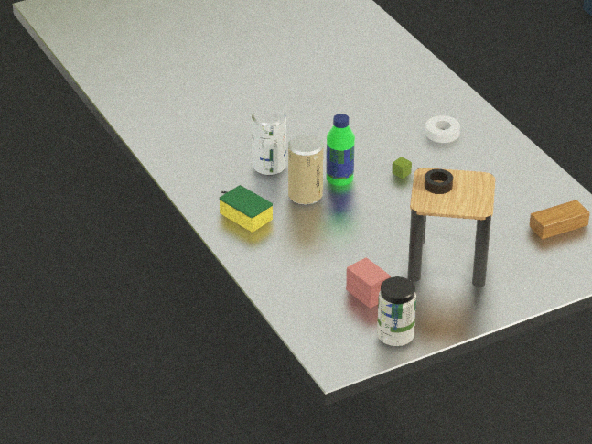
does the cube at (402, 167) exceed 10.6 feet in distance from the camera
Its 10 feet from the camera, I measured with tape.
No.
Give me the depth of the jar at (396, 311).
About 8.7 feet.
